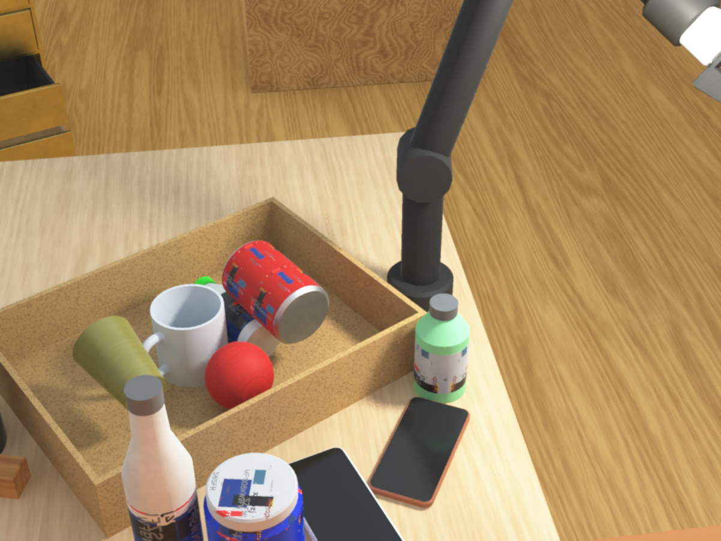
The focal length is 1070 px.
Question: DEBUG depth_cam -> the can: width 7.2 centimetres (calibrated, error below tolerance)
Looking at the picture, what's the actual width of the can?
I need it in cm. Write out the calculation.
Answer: Actual size = 7.2 cm, as given
There's nothing to calculate: the width is 7.2 cm.
